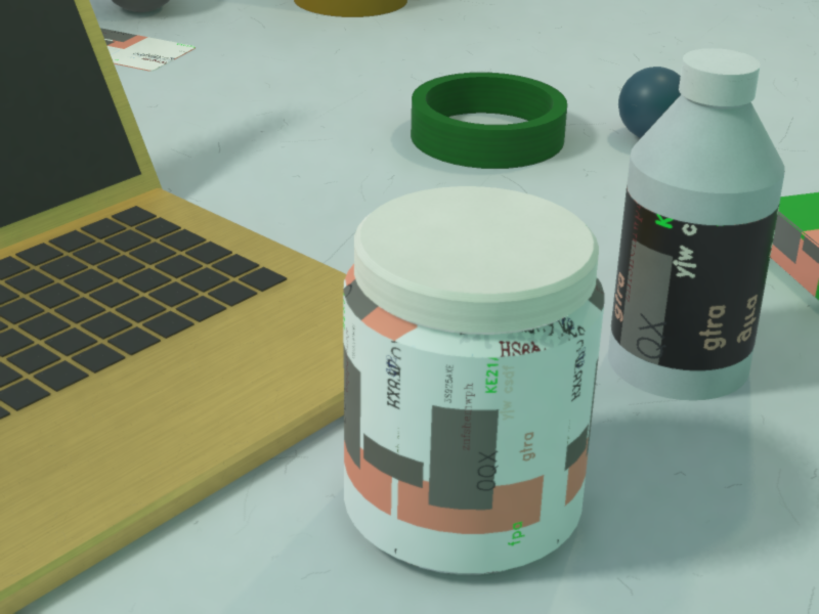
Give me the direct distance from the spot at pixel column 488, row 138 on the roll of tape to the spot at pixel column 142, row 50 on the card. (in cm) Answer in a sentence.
That's roughly 29.2 centimeters.

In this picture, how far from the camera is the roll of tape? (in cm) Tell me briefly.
About 77.2 centimeters.

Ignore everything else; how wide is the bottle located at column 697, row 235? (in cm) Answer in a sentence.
I'd estimate 6.1 centimeters.

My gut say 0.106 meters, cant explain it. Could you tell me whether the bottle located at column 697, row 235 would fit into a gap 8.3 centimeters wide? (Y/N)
Y.

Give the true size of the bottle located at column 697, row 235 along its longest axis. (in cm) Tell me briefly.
Around 14.7 centimeters, longest side.

